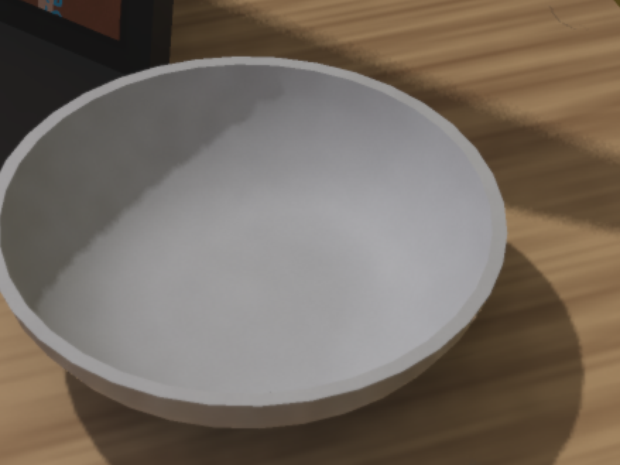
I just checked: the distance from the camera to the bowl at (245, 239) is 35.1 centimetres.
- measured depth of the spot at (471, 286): 31.8 centimetres
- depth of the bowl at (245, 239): 35.1 centimetres
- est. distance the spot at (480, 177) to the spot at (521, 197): 4.2 centimetres
